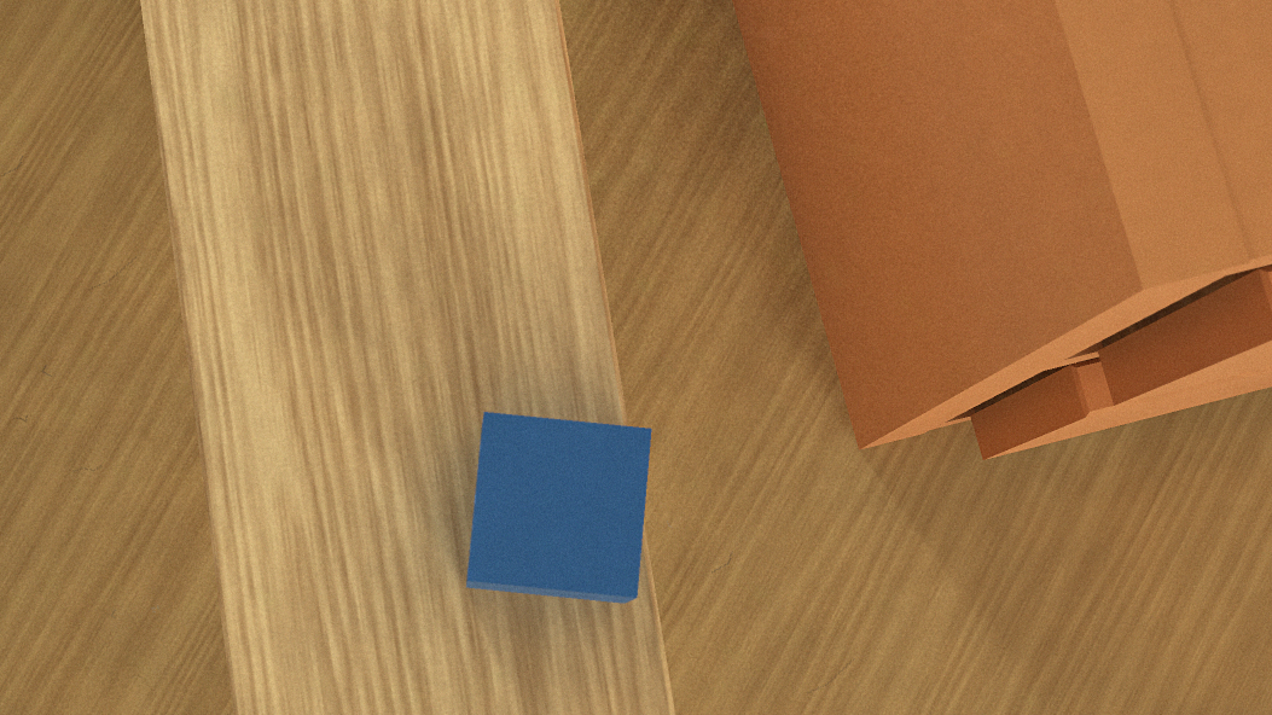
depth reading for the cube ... 42.3 cm
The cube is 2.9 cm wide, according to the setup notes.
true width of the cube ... 2.9 cm
